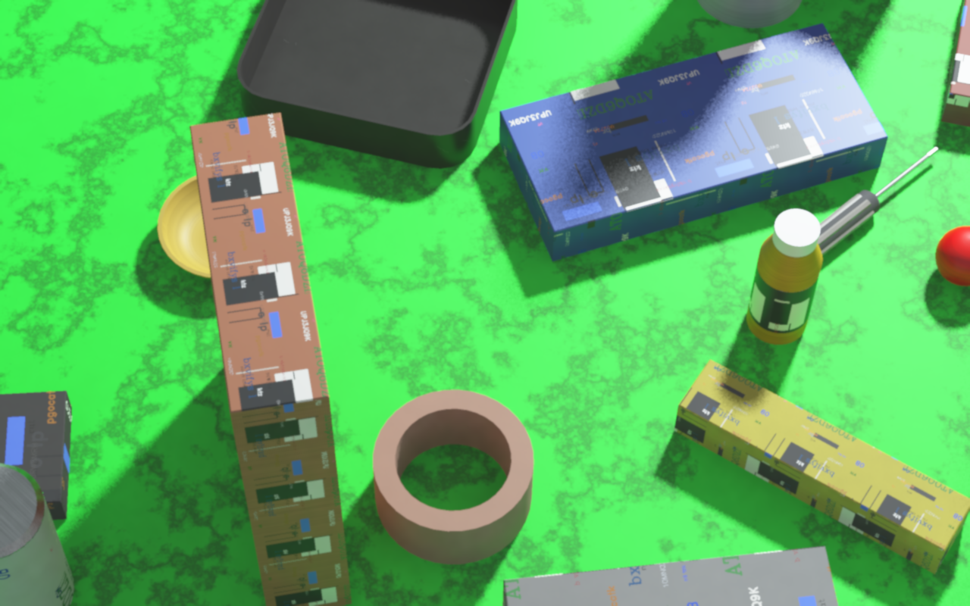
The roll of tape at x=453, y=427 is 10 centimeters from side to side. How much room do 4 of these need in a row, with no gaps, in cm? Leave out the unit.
40
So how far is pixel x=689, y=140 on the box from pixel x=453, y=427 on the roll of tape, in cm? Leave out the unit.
28
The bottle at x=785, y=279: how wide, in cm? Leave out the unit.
4
